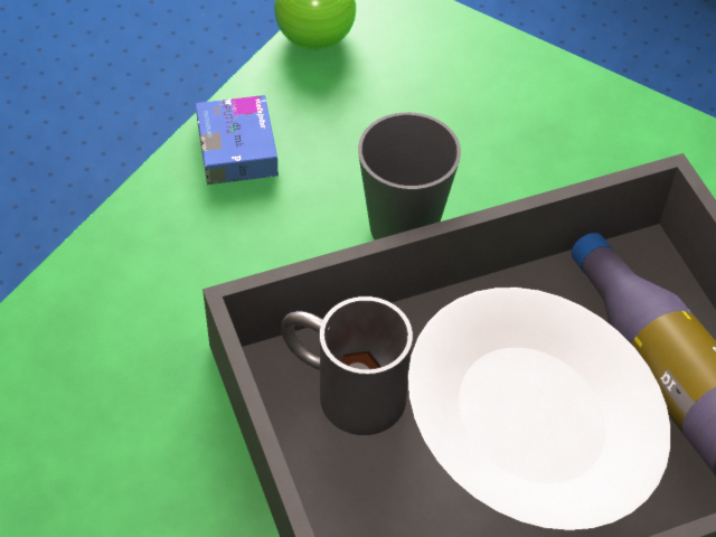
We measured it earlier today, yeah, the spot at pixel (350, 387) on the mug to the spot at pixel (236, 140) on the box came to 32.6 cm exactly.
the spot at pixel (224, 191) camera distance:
126.7 cm
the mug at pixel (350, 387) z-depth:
105 cm
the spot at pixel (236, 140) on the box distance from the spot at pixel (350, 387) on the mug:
32.6 cm
